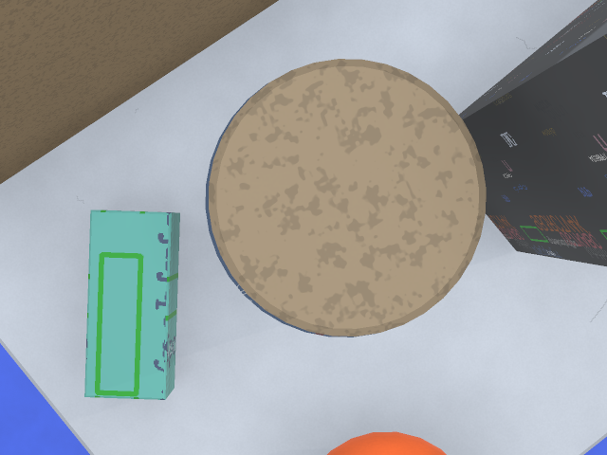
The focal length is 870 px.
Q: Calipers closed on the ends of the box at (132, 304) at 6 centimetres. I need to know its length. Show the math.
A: Real span = 6.0 cm (given)
There's nothing to calculate: the length is 6.0 cm.
